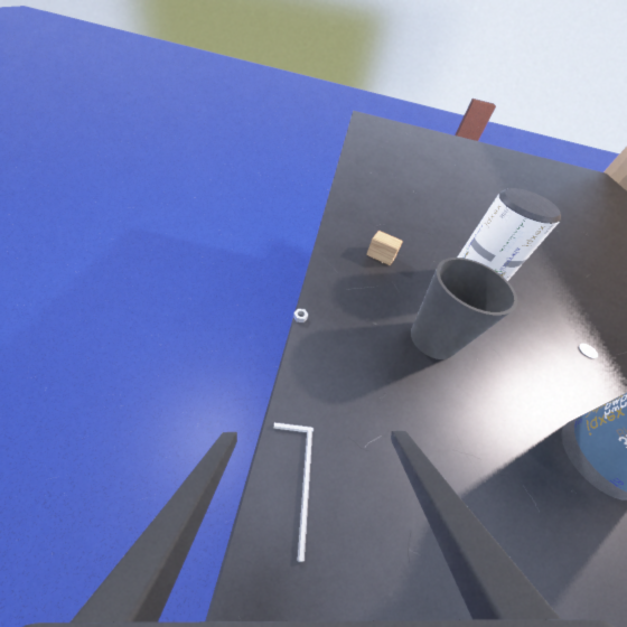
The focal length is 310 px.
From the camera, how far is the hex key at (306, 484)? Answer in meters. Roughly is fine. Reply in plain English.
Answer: 0.22 meters or so.
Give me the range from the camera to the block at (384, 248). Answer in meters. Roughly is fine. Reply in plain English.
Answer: Approximately 0.4 meters.
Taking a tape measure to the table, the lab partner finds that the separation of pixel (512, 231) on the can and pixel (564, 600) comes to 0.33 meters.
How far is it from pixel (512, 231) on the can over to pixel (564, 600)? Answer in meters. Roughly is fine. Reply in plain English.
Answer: 0.33 meters
